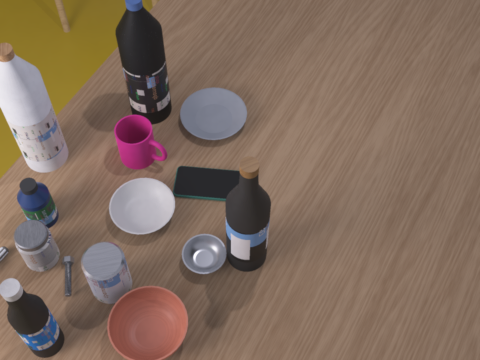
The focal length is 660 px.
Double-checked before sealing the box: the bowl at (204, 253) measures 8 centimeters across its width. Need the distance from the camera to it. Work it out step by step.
Physical size = 8.0 cm (as stated)
Opposite edges: (182, 254), (226, 254)
Size in the image = 226 - 182 = 44 px
Depth = focal length * physical size / size in the image = 660 * 8.0 / 44 = 120.0 cm
